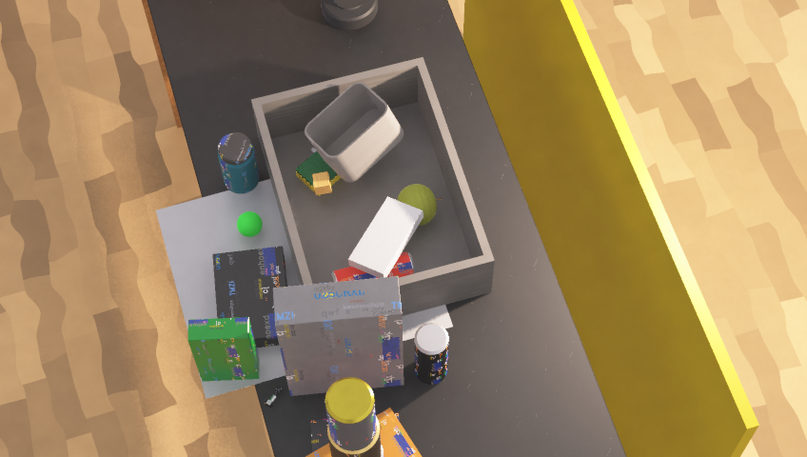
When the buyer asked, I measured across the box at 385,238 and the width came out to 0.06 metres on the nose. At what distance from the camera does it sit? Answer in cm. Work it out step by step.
True span = 6.0 cm, as given
Endpoints: (368, 227), (402, 248)
Apparent span = √((402 - 368)² + (248 - 227)²) = 40 px
Focal length ≈ 1490 px
Depth = focal length · true span / apparent span = 1490 · 6.0 / 40 = 223.5 cm
